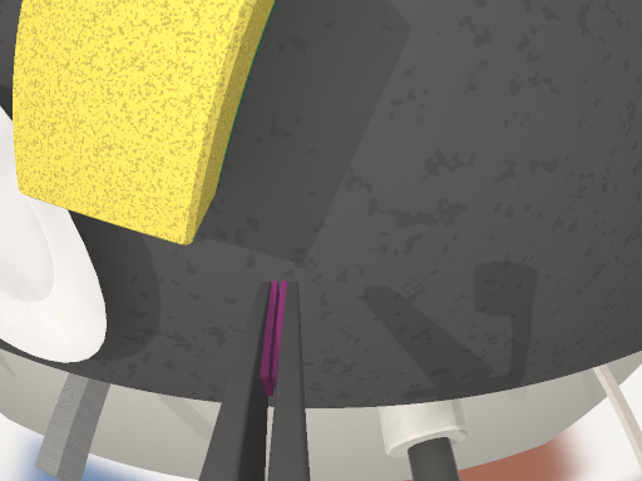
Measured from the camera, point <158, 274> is 14cm away.
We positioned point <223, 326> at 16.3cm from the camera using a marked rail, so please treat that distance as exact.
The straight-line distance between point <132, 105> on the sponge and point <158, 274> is 9.9cm.
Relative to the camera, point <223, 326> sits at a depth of 16.3cm.
